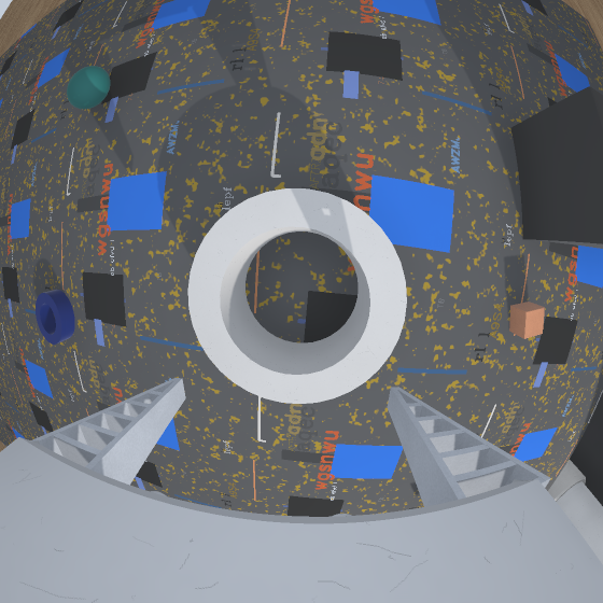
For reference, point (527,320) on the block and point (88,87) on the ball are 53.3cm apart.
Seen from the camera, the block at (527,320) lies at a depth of 20.4cm.
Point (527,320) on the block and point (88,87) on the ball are 53.3cm apart.
